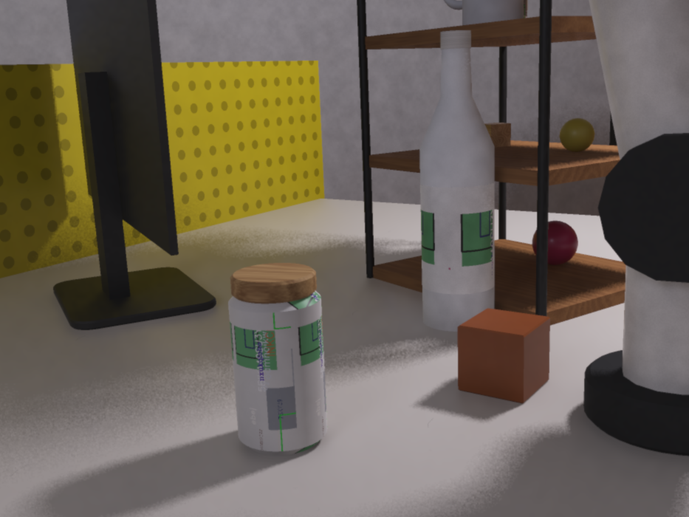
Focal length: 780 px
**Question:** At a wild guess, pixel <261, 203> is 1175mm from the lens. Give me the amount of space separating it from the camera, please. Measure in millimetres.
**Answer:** 1585

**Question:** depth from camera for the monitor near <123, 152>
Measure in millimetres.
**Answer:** 881

